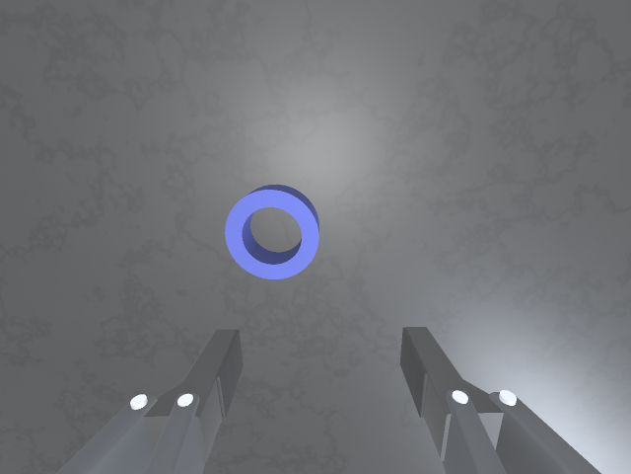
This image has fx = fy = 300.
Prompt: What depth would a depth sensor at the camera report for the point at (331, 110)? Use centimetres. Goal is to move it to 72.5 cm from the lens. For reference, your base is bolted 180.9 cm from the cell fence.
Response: 15.6 cm

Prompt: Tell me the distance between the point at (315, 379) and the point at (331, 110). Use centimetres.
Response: 17.6 cm

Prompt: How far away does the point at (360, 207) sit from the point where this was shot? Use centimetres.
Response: 17.1 cm

